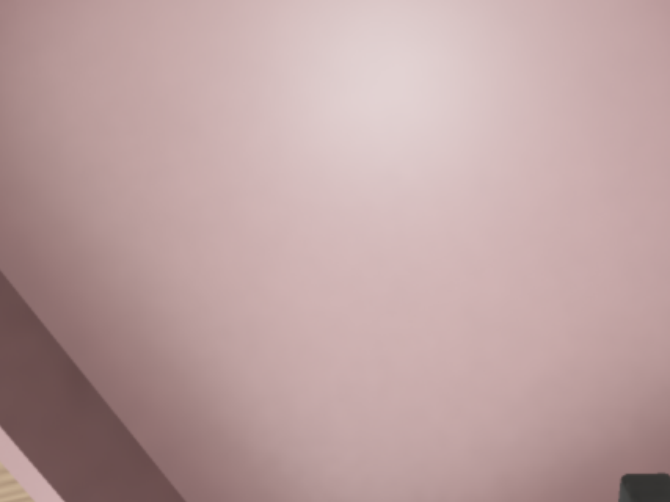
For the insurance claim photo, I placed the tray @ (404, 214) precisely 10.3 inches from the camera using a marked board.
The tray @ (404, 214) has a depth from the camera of 10.3 inches.
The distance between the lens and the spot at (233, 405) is 11.3 inches.
